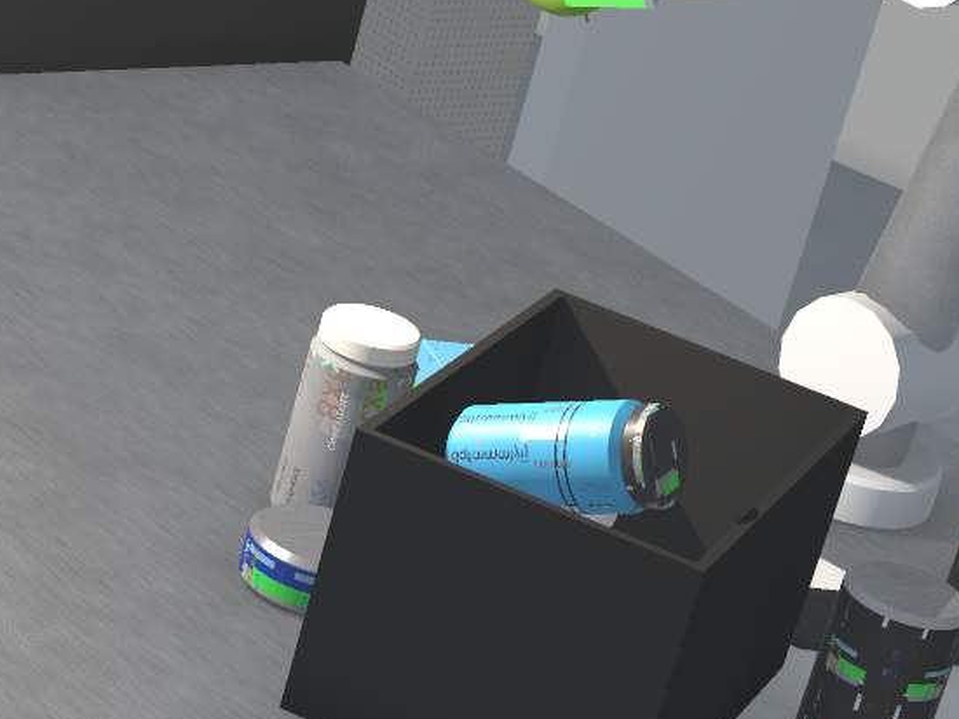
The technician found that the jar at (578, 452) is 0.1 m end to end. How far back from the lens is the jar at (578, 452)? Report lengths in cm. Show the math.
Real size = 10.0 cm, as given
Edges: (445, 457), (687, 457)
Size in pixels = 687 - 445 = 242 px
Focal length ≈ 3860 px
Distance from the camera = focal length · real size / size in pixels = 3860 · 10.0 / 242 = 159.5 cm
